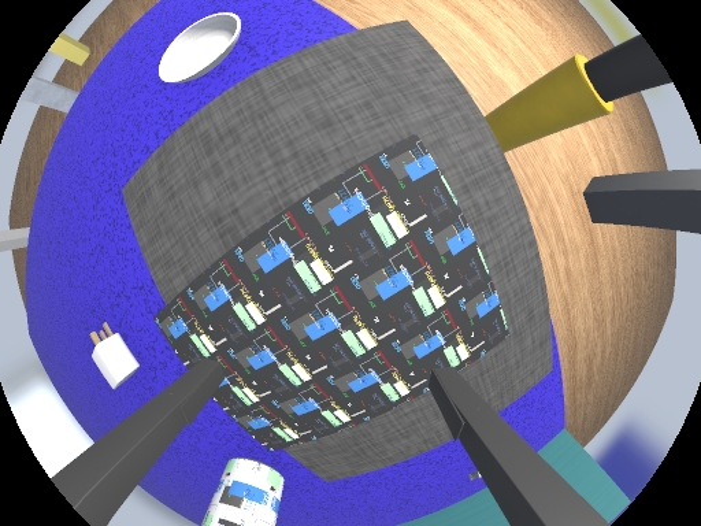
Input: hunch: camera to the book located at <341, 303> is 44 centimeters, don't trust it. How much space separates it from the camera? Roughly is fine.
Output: The book located at <341, 303> sits 14 centimeters from the camera.
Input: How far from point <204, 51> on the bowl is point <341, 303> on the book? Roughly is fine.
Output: Point <341, 303> on the book and point <204, 51> on the bowl are 25 centimeters apart.
